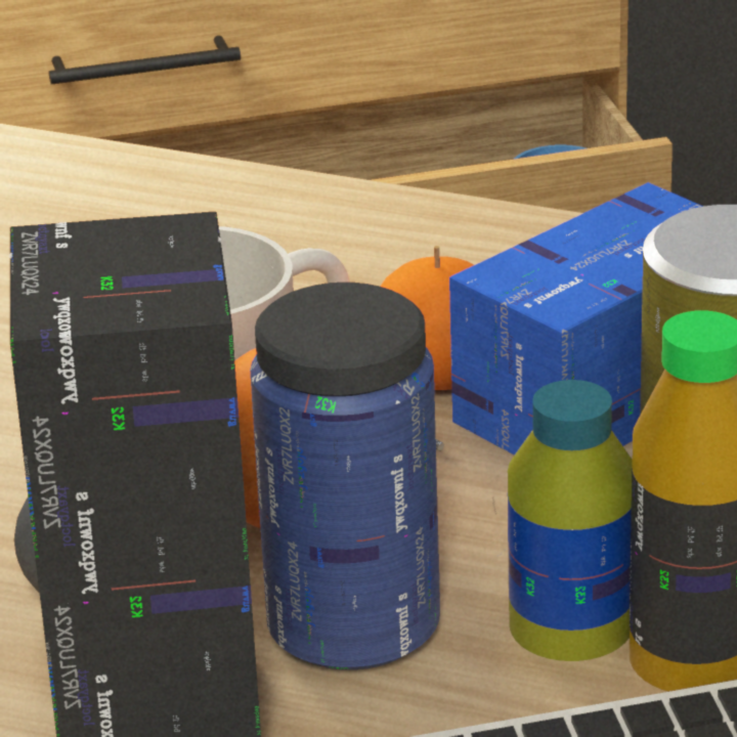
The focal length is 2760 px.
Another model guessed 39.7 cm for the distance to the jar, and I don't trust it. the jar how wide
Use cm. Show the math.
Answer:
Depth: about 103.8 cm
Edge pixels: (257, 481), (436, 470)
Apparent size = sqrt((436 - 257)^2 + (481 - 470)^2) = 179 px
True size = depth * apparent size / focal length = 103.8 * 179 / 2760 = 6.7 cm
